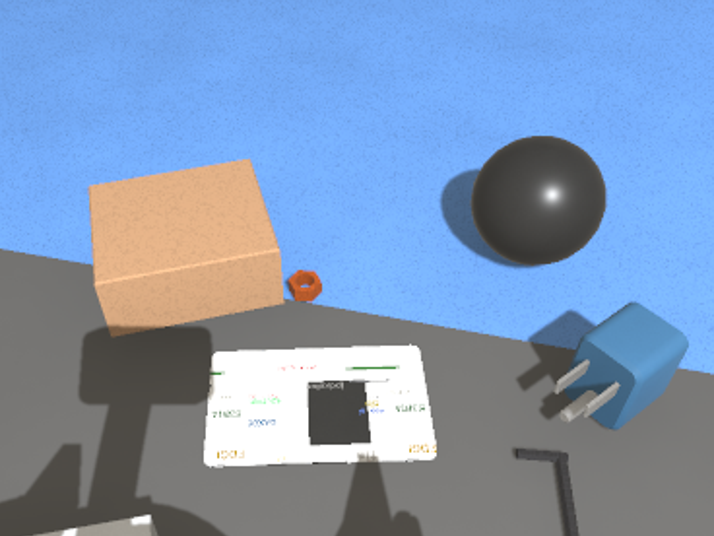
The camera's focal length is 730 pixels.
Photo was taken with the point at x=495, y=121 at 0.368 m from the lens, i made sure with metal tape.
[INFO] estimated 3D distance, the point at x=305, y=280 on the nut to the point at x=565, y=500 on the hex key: 0.12 m
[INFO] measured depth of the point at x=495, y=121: 0.368 m
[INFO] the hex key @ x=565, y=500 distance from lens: 0.218 m
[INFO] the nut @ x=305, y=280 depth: 0.281 m
